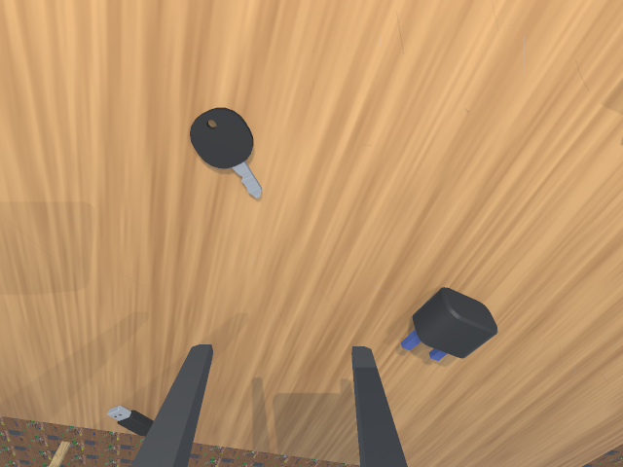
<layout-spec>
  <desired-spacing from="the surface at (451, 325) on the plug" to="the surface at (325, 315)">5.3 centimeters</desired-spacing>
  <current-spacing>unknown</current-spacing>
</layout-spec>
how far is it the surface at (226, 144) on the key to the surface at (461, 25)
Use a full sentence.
Between the surface at (226, 144) on the key and the surface at (461, 25), the distance is 10.1 centimeters.
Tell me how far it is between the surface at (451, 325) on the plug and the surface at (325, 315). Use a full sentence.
The straight-line distance between the surface at (451, 325) on the plug and the surface at (325, 315) is 7.2 centimeters.
